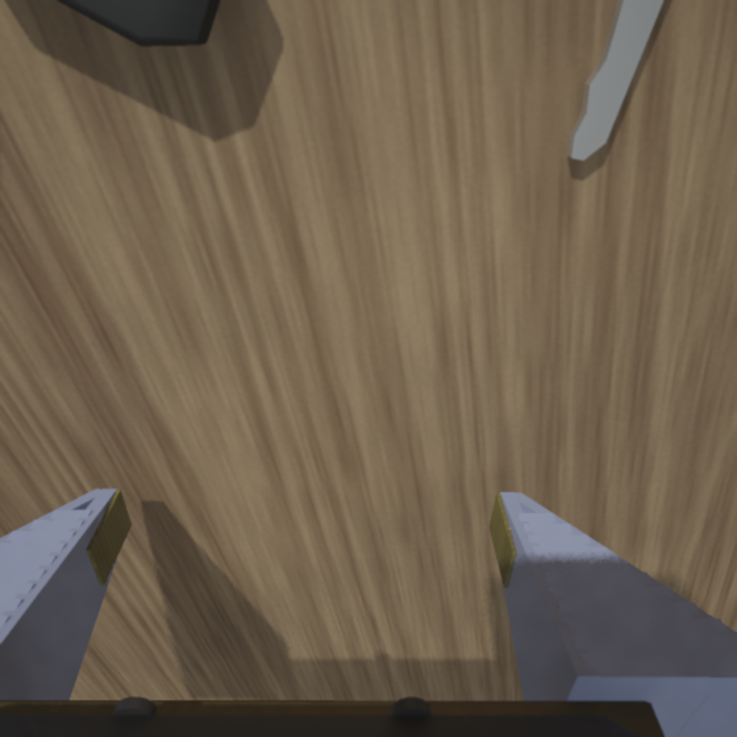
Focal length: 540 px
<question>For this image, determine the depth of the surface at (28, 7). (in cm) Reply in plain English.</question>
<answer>Measured from the camera, the surface at (28, 7) is 7.3 centimeters away.</answer>
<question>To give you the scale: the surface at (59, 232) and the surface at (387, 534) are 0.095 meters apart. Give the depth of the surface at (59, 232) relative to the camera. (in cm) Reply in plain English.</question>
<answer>The camera is separated from the surface at (59, 232) by 9 centimeters.</answer>
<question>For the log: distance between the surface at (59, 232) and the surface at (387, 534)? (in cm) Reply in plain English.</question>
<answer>The distance from the surface at (59, 232) to the surface at (387, 534) is 9.5 centimeters.</answer>
